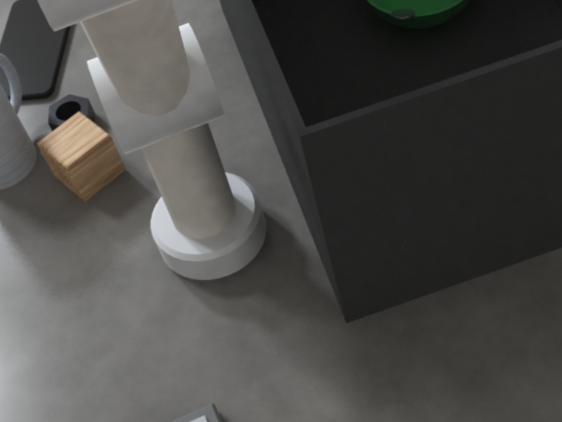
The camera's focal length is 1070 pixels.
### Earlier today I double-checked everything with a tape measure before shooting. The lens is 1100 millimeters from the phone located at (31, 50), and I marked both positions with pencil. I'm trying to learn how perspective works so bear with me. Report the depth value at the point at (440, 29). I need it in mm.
1019 millimeters

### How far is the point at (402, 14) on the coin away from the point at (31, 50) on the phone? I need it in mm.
388 millimeters

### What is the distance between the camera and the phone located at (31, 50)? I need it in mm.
1100 millimeters

